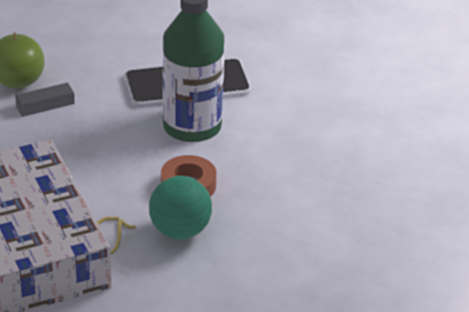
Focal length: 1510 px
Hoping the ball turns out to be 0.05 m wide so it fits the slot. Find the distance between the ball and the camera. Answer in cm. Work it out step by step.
Physical span ~ 6.5 cm
Edge pixels: (148, 207), (211, 207)
Span in the image = 211 - 148 = 63 px
Depth = focal length * physical span / span in the image = 1510 * 6.5 / 63 = 155.8 cm
